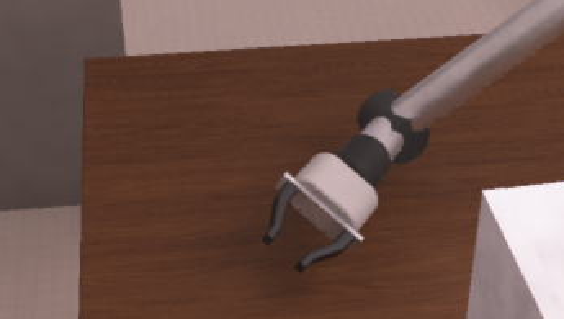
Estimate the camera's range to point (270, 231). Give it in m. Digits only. 1.179
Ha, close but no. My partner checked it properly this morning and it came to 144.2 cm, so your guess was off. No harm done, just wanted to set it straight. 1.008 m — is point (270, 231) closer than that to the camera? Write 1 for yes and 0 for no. 0
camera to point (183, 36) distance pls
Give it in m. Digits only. 3.607
